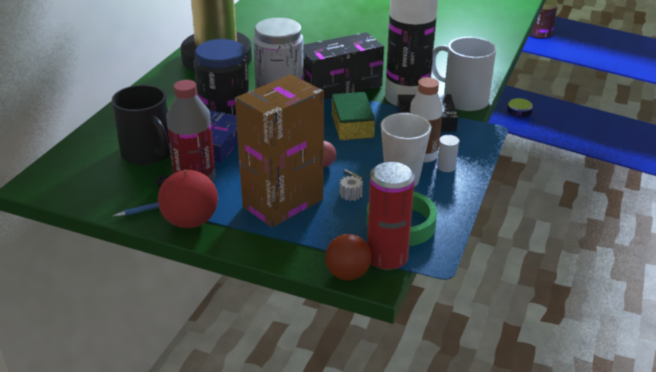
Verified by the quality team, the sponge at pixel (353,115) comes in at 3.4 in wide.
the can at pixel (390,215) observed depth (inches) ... 51.8
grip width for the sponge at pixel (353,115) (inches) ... 3.4
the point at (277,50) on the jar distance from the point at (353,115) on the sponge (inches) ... 8.6
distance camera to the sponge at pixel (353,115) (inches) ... 67.5
